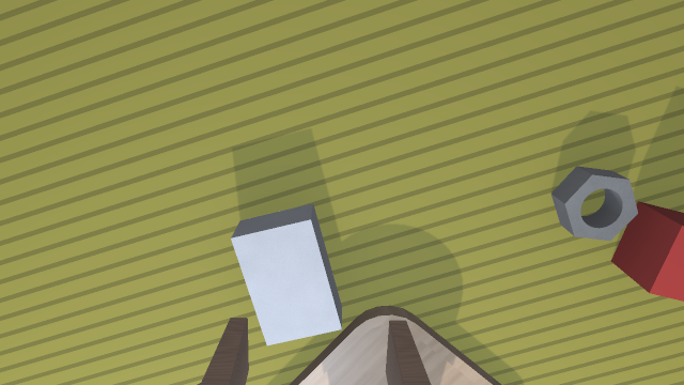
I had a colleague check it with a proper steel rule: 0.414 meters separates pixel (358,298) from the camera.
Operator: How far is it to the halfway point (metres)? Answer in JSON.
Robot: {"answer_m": 0.207}
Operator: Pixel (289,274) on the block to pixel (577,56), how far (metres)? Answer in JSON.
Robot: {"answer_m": 0.259}
